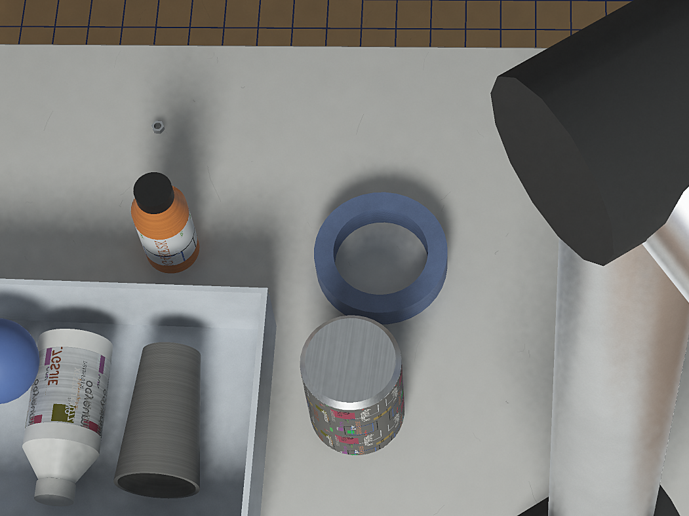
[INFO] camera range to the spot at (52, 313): 1.35 meters
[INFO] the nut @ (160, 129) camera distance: 1.43 meters
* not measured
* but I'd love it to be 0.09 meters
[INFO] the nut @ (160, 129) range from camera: 1.43 meters
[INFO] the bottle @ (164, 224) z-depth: 1.31 meters
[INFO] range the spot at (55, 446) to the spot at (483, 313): 0.35 meters
